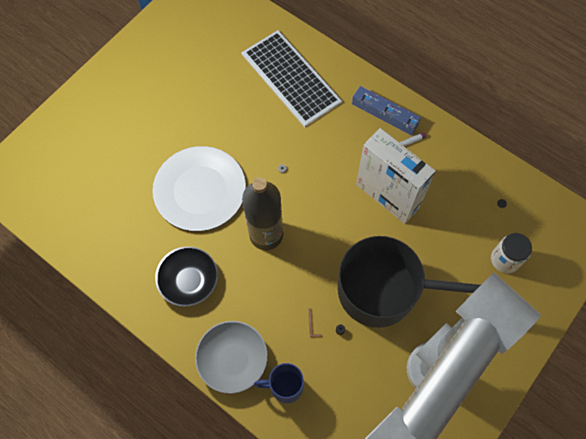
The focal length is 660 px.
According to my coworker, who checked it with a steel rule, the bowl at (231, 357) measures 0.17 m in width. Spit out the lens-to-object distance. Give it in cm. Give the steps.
Physical size ≈ 17.0 cm, as given
Edge pixels: (205, 382), (256, 331)
Size in pixels = √((256 − 205)² + (382 − 331)²) = 72 px
Distance from the camera = focal length × physical size ÷ size in pixels = 660 × 17.0 ÷ 72 = 155.8 cm
